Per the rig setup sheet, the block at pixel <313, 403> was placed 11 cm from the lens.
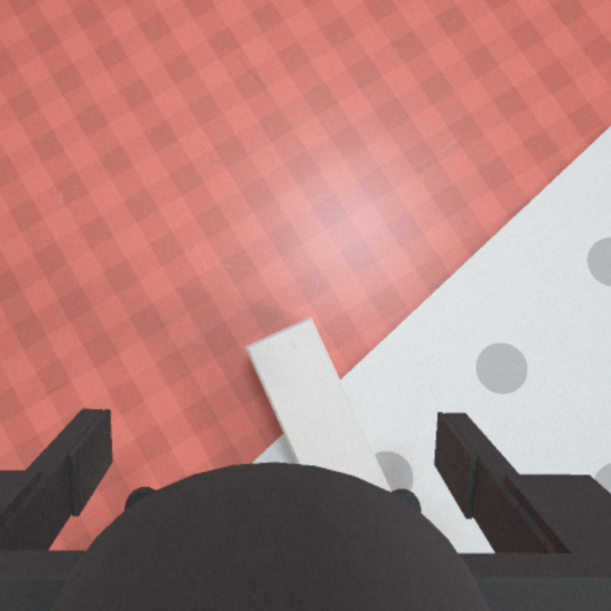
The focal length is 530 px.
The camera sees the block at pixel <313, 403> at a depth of 11 cm.
